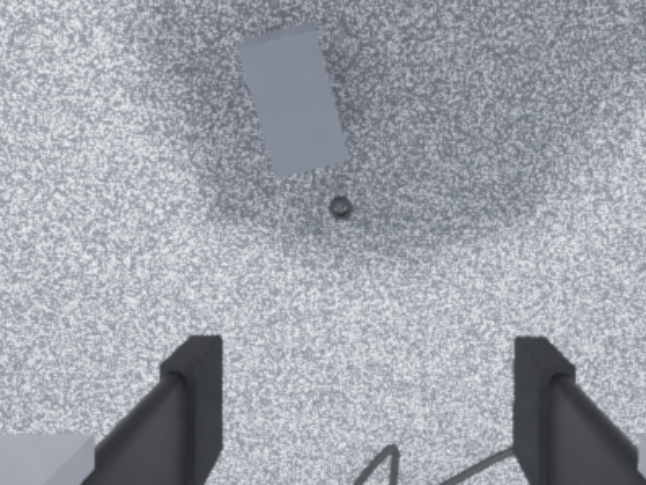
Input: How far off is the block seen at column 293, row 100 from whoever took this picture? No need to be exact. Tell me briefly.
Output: I'd estimate 35 cm.
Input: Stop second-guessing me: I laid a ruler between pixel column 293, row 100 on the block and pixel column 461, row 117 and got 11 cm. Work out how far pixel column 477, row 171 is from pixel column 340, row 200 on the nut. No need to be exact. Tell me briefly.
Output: Straight line: 8 cm.
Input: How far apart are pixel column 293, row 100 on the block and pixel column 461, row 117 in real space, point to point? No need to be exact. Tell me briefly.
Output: 11 cm, as you mentioned.
